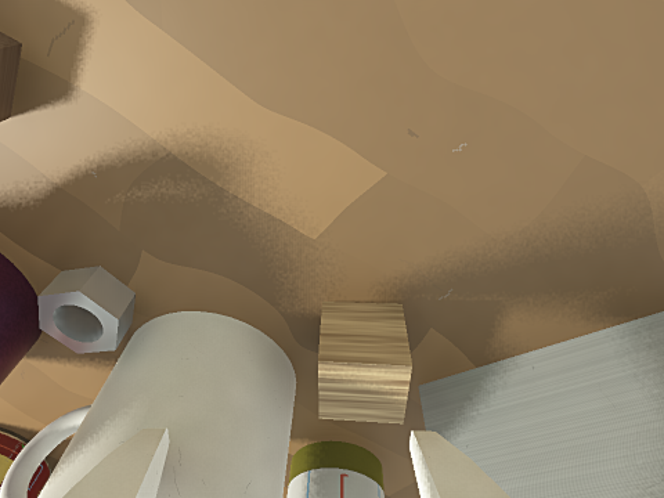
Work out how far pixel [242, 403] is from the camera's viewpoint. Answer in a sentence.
It's about 15.5 centimeters away.
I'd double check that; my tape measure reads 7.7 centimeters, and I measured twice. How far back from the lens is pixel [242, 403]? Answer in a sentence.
The depth is 7.7 centimeters.
